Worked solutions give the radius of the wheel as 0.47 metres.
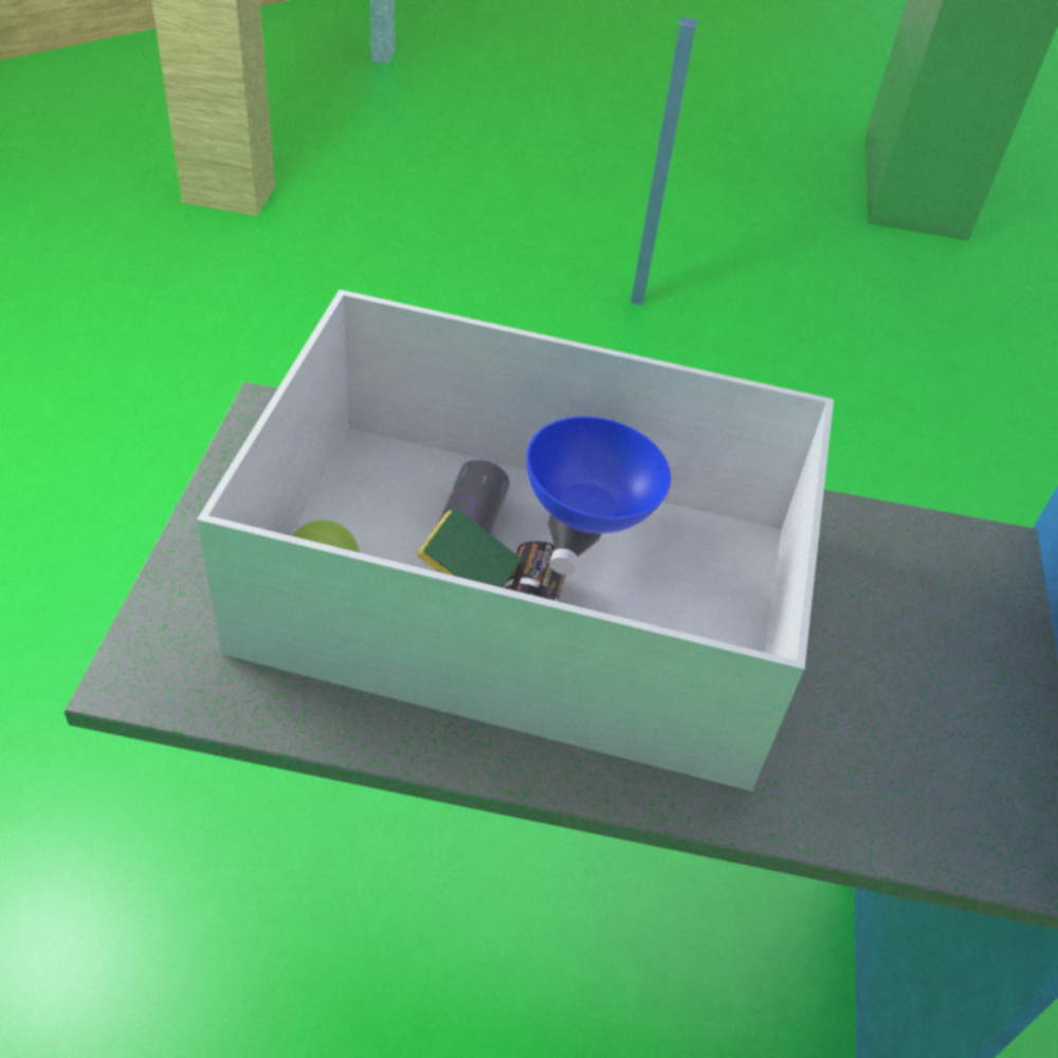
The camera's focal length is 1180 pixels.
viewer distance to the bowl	1.38 metres.
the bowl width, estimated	0.16 metres.
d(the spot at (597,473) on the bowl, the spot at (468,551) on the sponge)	0.18 metres.
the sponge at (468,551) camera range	1.33 metres.
